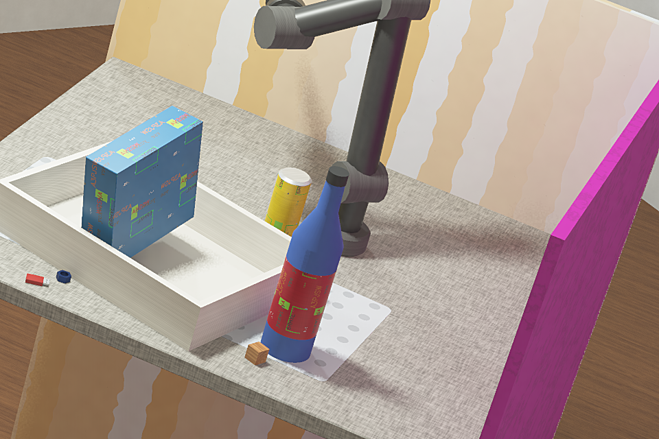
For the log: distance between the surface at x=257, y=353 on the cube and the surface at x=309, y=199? 0.57 meters
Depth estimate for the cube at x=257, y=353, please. 3.71 meters
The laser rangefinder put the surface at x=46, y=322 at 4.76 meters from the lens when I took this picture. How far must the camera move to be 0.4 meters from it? 4.36 meters
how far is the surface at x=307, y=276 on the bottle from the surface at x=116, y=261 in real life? 0.28 meters
